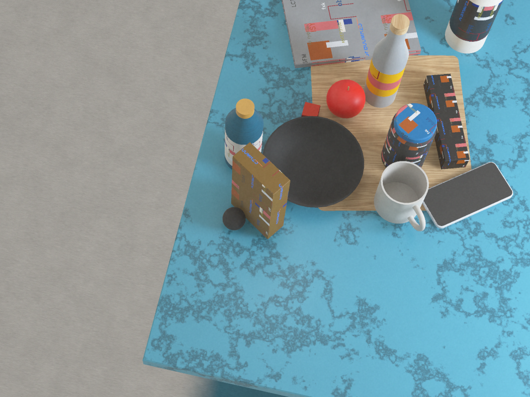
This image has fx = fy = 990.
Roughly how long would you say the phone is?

0.16 m

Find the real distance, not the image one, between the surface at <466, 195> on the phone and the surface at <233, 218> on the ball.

0.41 m

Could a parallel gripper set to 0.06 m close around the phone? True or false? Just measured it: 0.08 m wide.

false

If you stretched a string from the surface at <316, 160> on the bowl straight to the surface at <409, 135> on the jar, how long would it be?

0.21 m

